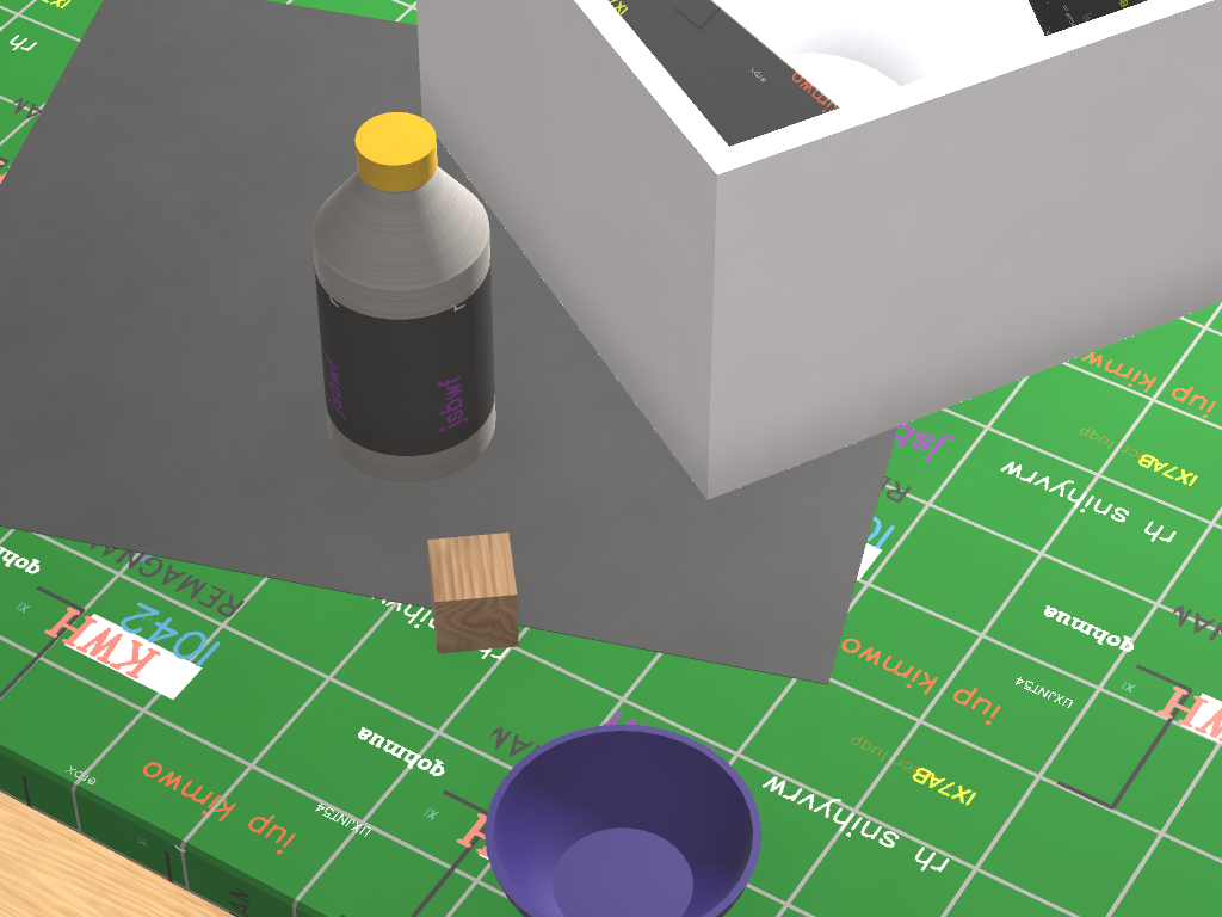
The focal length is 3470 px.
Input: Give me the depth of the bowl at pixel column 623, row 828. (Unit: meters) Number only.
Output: 1.25
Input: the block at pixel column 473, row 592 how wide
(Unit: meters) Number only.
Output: 0.03
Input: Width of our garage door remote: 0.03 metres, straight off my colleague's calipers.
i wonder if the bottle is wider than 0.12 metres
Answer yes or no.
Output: No.
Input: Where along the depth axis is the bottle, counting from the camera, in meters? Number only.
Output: 1.3
